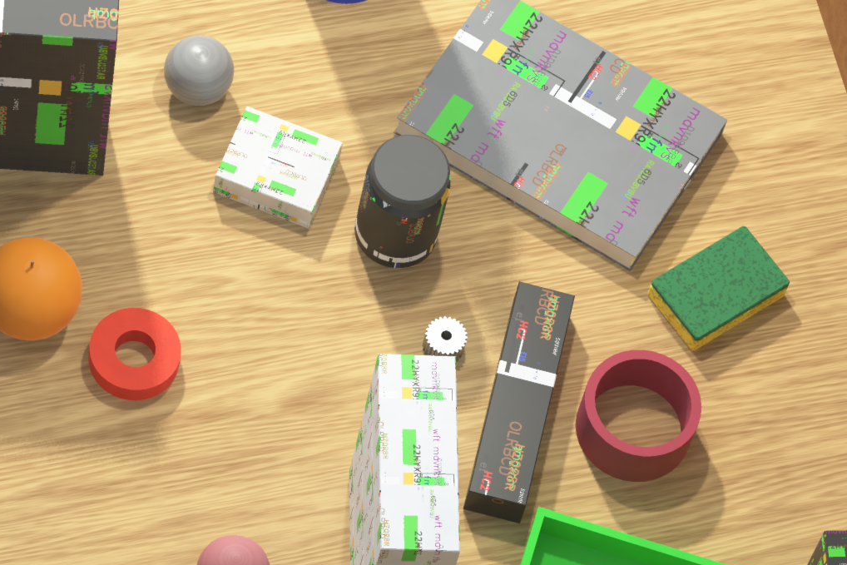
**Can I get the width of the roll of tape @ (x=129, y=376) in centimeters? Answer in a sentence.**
Edge to edge, the roll of tape @ (x=129, y=376) spans 7cm.

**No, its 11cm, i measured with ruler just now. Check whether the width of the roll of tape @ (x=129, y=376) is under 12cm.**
yes

